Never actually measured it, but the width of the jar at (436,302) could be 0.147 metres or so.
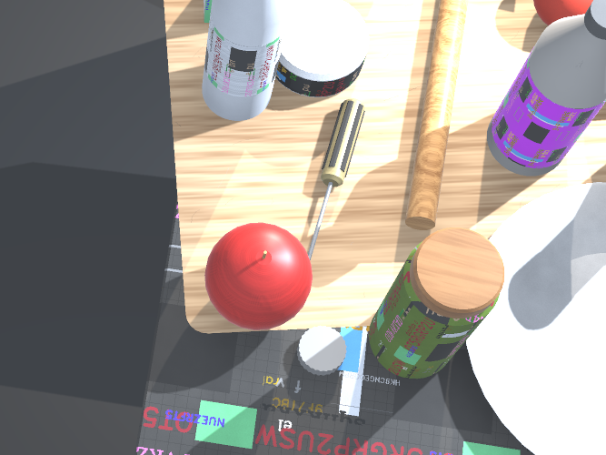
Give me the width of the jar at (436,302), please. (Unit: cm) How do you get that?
Distance from the camera ~ 84.9 cm
Endpoints: (399, 272), (472, 333)
Size in pixels = sqrt((472 - 399)**2 + (333 - 272)**2) = 95 px
Focal length ~ 1210 px
Actual size = distance from the camera * size in pixels / focal length = 84.9 * 95 / 1210 = 6.7 cm
